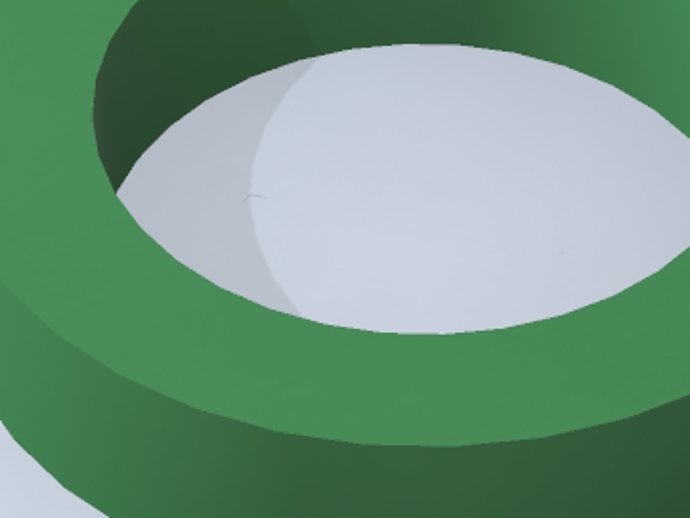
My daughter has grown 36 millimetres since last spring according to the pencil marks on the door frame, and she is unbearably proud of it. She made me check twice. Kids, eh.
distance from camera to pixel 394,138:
771 millimetres
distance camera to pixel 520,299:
751 millimetres
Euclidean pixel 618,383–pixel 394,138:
75 millimetres
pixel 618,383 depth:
706 millimetres
